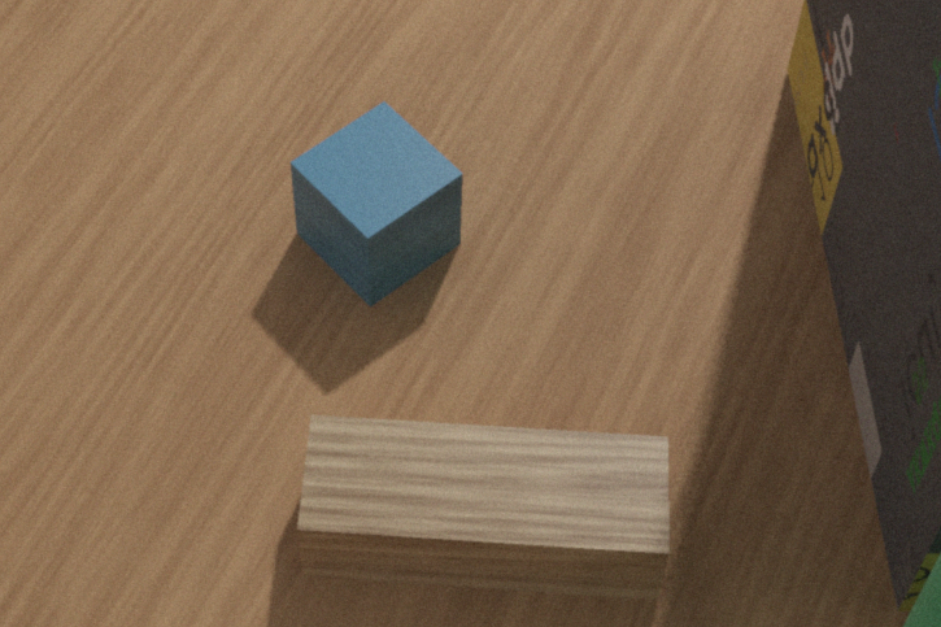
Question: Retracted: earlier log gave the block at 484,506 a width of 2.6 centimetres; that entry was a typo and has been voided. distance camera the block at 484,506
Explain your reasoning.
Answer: Actual span ≈ 3.5 cm
Opposite edges: (480, 587), (490, 426)
Span in pixels = √((490 − 480)² + (587 − 426)²) = 161 px
Focal length ≈ 1850 px
Distance = focal length × actual span / span in pixels = 1850 × 3.5 / 161 = 40.2 cm
